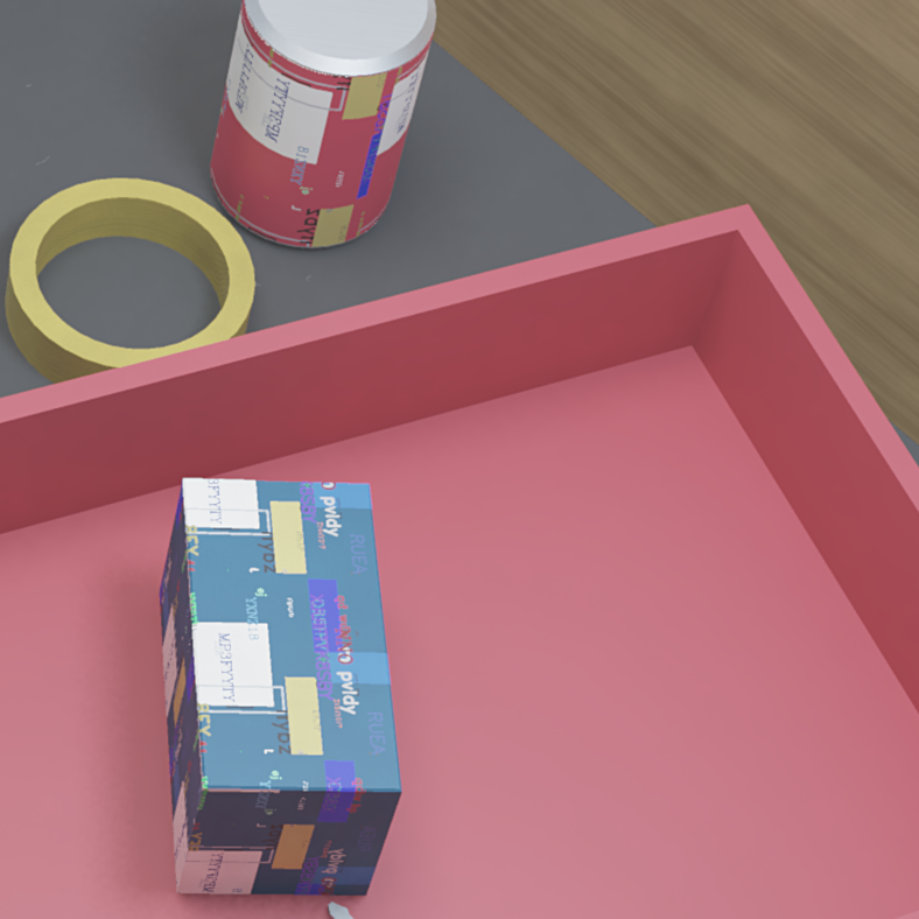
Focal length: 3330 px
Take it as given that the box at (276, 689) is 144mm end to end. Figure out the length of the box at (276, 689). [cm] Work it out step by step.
Physical size ≈ 14.4 cm, as given
No estimate is needed, so the answer is 14.4 cm.
